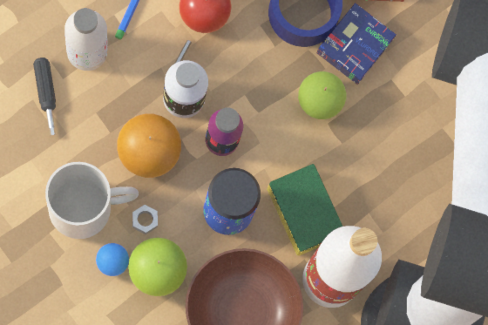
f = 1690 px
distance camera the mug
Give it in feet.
Approximately 7.3 feet.
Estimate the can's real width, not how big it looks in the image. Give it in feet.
Approximately 0.2 feet.
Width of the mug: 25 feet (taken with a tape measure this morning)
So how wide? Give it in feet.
Roughly 0.3 feet. The 25 feet figure must have the wrong number or unit.
